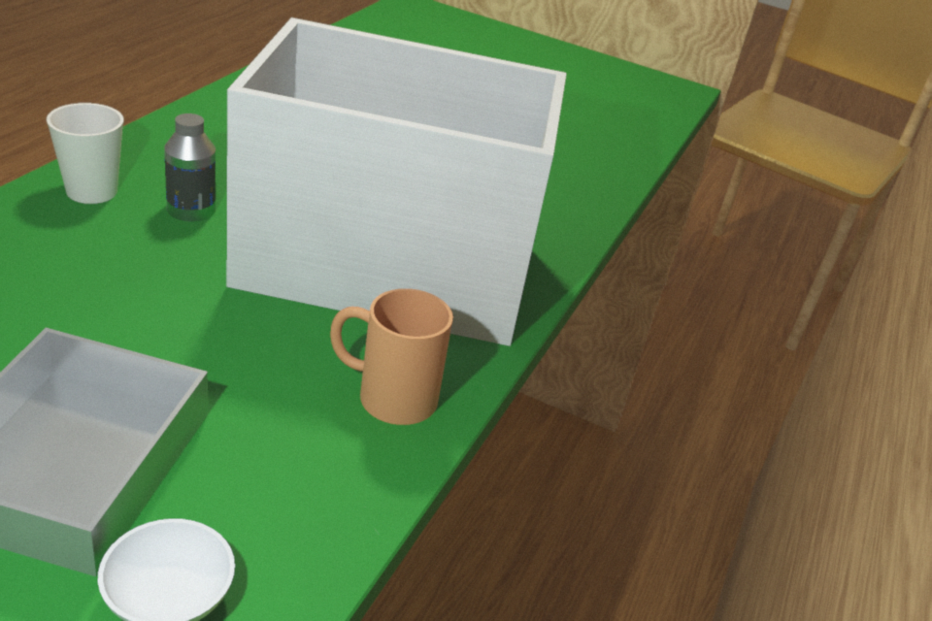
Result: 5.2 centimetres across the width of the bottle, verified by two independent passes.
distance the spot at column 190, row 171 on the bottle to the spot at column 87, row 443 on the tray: 36.2 centimetres.
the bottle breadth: 5.2 centimetres.
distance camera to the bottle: 104.6 centimetres.
